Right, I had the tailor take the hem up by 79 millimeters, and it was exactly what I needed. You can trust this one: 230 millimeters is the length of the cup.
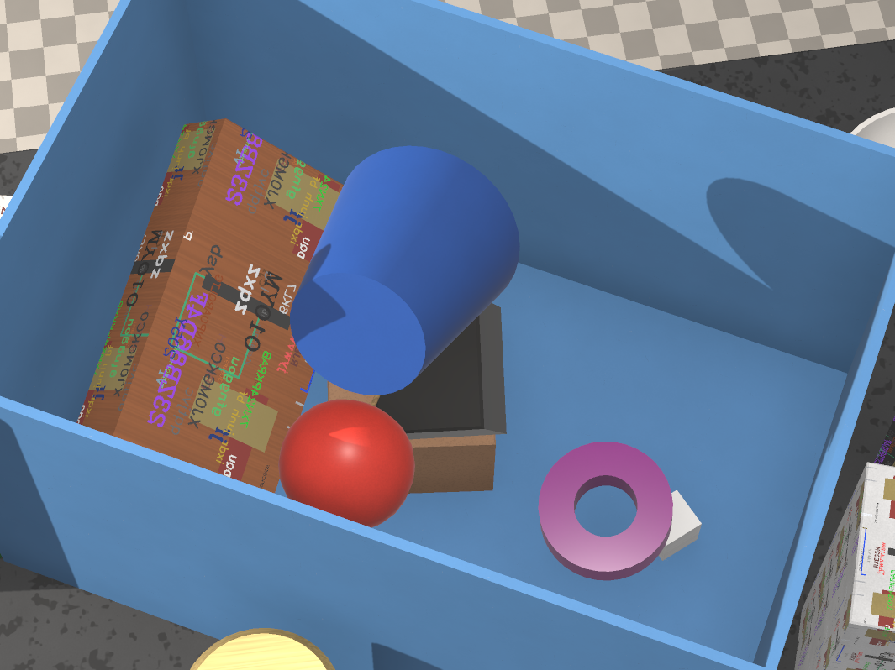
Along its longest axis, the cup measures 230 millimeters.
